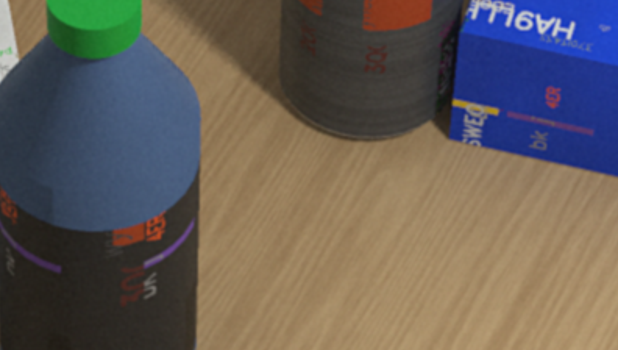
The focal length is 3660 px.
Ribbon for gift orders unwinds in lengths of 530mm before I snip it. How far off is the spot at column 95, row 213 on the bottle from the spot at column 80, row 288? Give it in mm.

38

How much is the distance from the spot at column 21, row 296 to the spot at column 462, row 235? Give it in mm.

186

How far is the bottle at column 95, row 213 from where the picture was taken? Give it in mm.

1169

